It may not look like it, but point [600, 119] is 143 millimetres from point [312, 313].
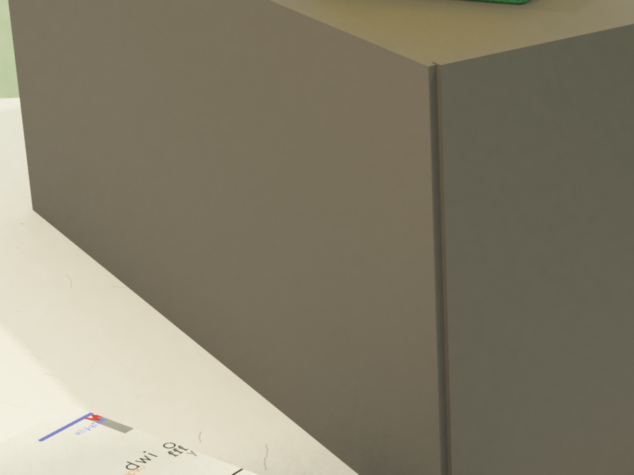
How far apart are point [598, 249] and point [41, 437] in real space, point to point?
~203 millimetres
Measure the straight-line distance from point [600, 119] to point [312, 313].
143 millimetres
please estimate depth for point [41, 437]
~624 millimetres
